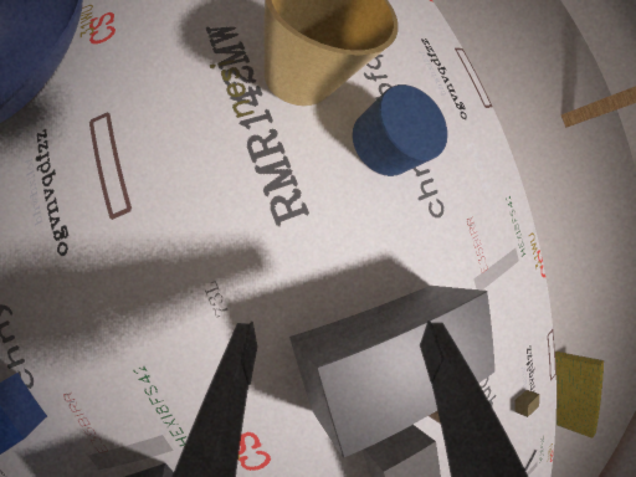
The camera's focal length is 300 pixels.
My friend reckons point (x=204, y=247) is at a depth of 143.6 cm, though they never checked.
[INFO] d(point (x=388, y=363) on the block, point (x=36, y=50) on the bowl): 33.4 cm
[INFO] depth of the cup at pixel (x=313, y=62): 13.5 cm
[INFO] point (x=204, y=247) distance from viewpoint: 17.2 cm
